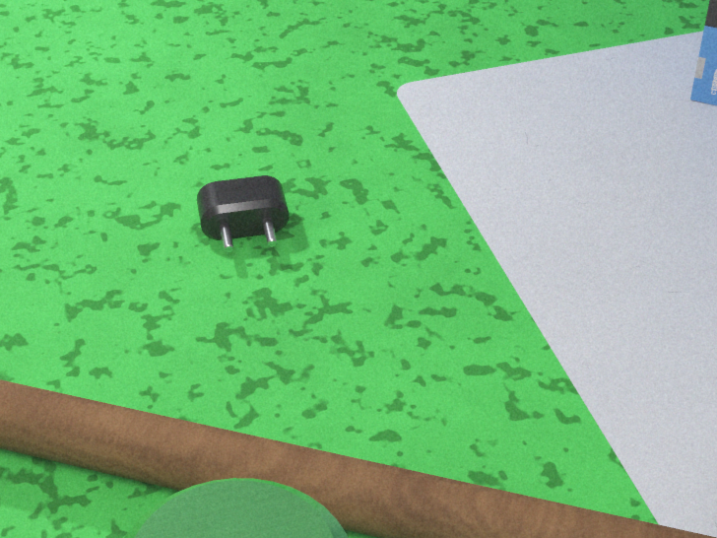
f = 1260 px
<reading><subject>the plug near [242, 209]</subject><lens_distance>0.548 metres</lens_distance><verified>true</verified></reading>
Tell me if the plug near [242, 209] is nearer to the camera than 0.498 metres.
No
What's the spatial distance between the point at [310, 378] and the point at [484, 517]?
Straight line: 0.108 metres.
